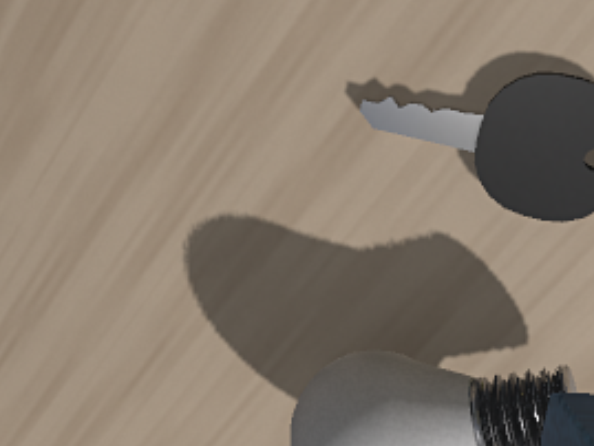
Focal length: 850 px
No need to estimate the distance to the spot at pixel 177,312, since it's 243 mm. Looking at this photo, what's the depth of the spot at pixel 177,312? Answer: 243 mm.
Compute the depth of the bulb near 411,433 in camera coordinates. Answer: 193 mm.
